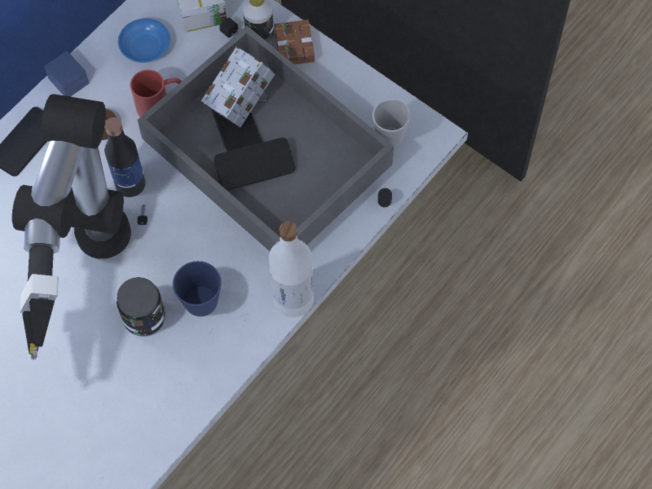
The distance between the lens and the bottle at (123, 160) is 2.62 m.
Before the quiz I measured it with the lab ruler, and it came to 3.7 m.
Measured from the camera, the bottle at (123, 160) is 3.7 m away.
